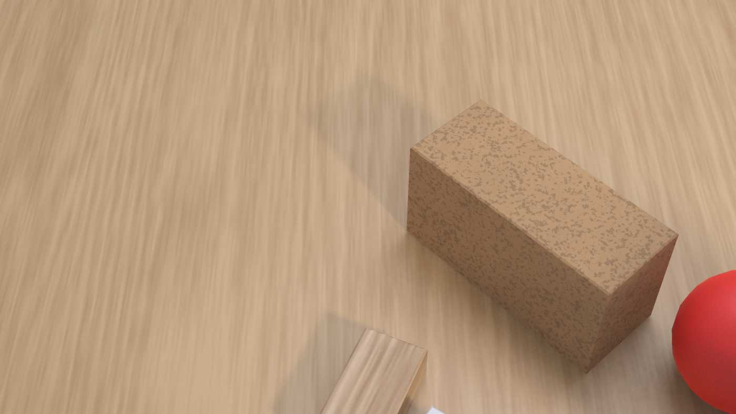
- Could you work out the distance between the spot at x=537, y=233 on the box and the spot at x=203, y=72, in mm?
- 242 mm
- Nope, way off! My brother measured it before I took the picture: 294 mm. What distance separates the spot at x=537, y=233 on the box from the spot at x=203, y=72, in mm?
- 294 mm
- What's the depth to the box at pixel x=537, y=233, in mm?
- 541 mm
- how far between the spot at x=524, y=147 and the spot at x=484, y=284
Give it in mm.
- 81 mm
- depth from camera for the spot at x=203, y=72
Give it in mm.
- 730 mm
